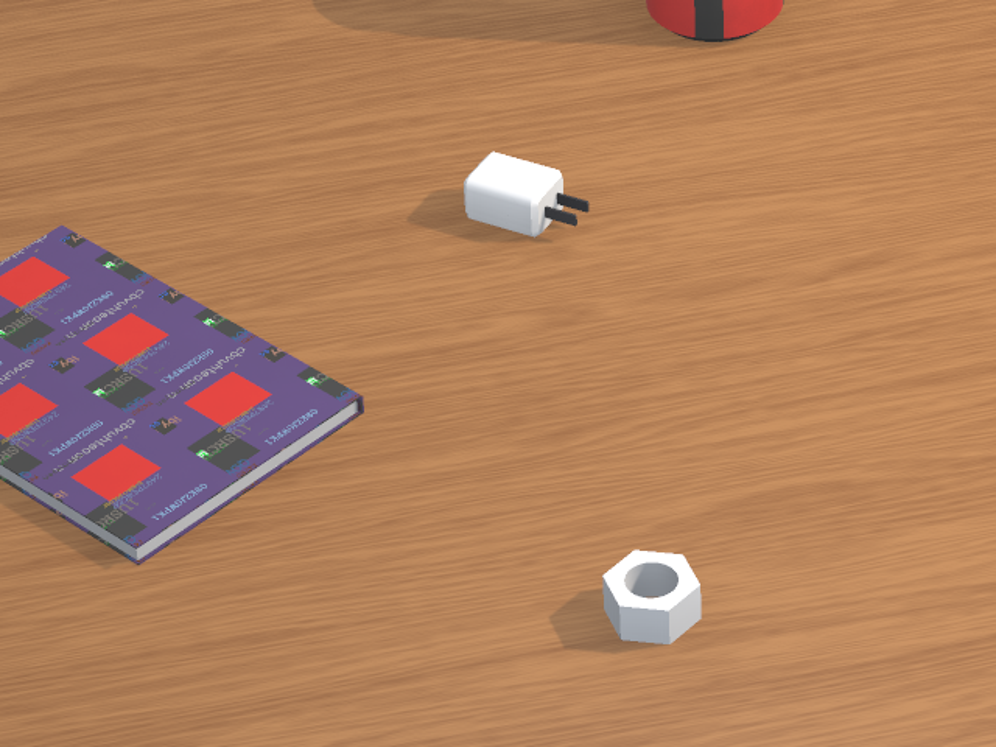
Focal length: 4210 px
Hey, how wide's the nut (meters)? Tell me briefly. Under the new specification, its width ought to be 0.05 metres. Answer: Approximately 0.04 metres.
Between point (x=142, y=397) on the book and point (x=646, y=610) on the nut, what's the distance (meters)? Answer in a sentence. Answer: It's about 0.29 metres.
